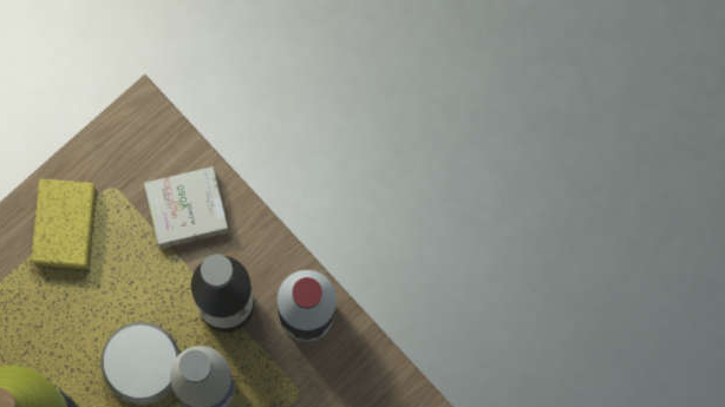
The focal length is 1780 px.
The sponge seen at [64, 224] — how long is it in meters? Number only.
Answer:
0.1
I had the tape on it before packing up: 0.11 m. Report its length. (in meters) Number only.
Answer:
0.11
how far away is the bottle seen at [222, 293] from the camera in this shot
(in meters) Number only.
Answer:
2
